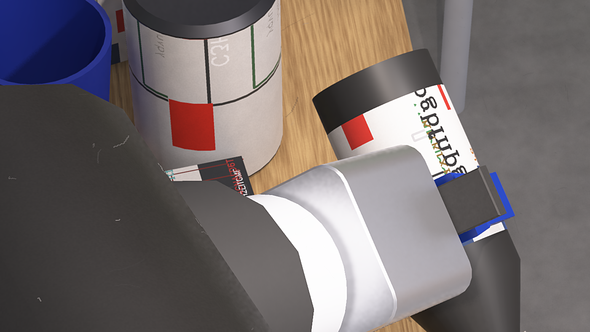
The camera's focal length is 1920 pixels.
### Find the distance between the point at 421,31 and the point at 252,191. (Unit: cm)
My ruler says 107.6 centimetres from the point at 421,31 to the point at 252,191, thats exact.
107.6 centimetres

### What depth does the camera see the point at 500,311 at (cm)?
62.8 centimetres

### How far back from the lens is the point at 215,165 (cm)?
81.8 centimetres

